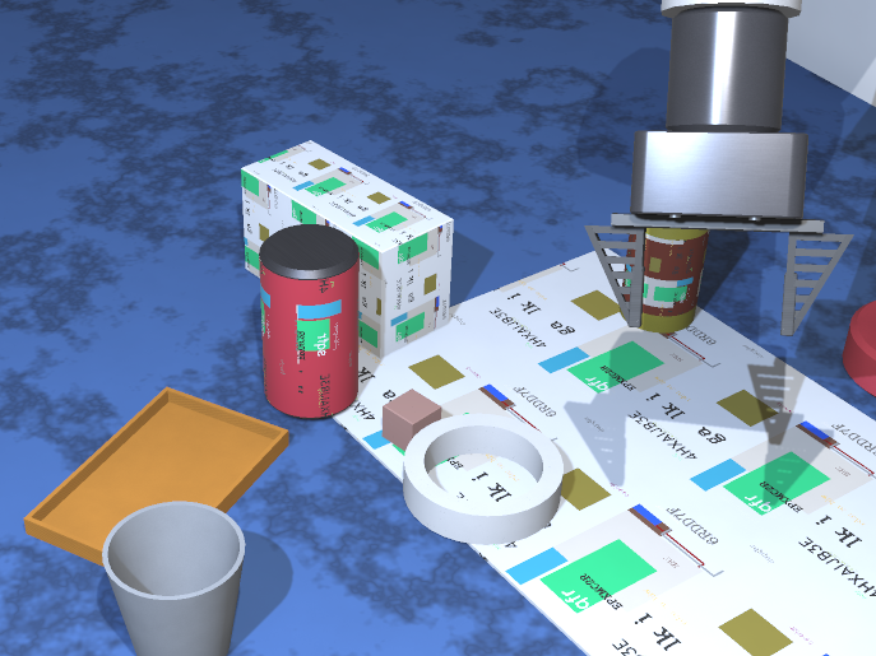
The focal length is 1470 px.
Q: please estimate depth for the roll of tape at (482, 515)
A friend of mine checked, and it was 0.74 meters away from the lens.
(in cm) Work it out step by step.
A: Distance from the camera ≈ 74.0 cm (from the question)
So the depth is 74.0 cm.
